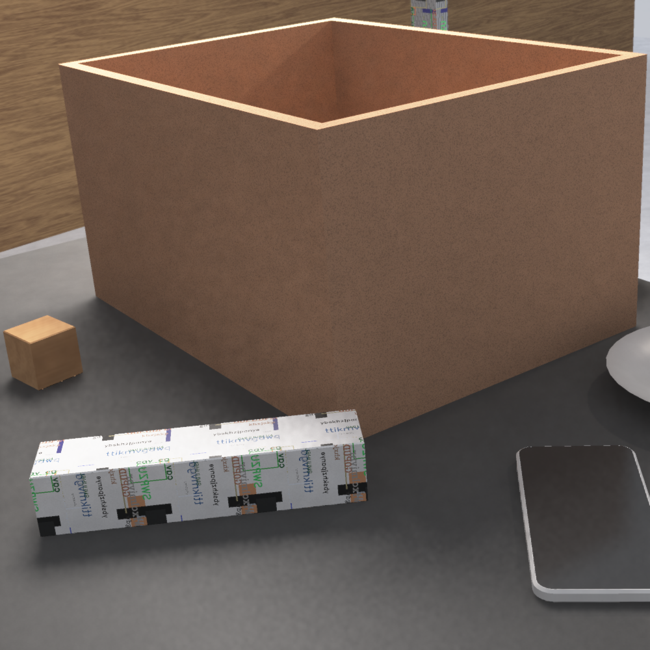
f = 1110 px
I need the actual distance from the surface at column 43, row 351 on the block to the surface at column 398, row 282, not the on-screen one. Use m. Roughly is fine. The 3D distance between the surface at column 43, row 351 on the block and the surface at column 398, row 282 comes to 0.3 meters.
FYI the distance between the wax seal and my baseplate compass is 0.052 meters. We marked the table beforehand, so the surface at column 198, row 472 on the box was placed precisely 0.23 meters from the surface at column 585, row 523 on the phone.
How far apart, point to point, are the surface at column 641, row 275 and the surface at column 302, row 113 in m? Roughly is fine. The straight-line distance between the surface at column 641, row 275 and the surface at column 302, row 113 is 1.94 meters.
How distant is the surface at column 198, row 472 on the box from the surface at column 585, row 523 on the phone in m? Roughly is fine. The segment joining the surface at column 585, row 523 on the phone and the surface at column 198, row 472 on the box has a length of 0.23 meters.
